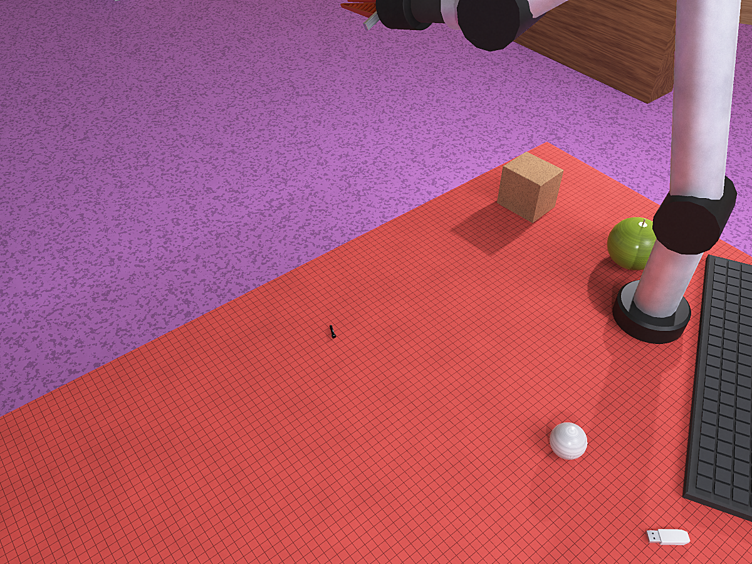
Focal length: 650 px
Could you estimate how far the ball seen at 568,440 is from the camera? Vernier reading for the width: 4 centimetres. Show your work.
Actual size = 4.0 cm (as stated)
Endpoints: (549, 441), (586, 441)
Apparent size = 586 - 549 = 37 px
Distance from the camera = focal length × actual size / apparent size = 650 × 4.0 / 37 = 70.3 cm
